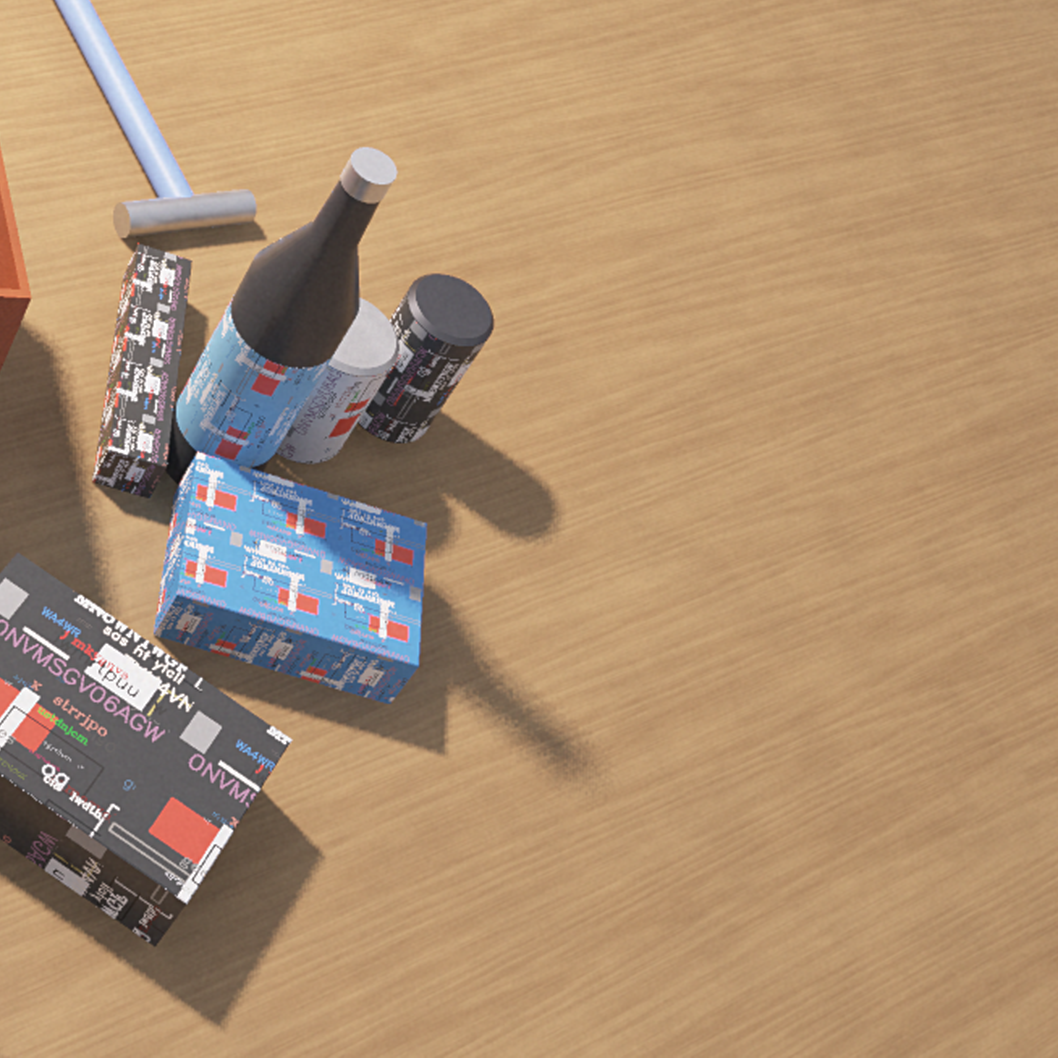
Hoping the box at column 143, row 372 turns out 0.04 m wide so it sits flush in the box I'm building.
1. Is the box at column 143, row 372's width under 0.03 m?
no
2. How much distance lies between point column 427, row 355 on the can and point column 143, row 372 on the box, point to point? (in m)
~0.2 m
